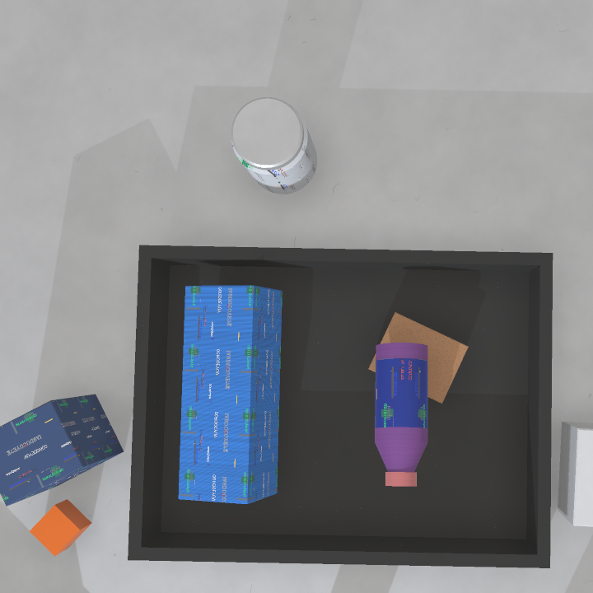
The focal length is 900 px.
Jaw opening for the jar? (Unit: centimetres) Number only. 7
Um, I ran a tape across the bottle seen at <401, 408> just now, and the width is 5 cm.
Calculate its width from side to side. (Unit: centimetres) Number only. 5
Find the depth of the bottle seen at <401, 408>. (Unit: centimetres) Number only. 85
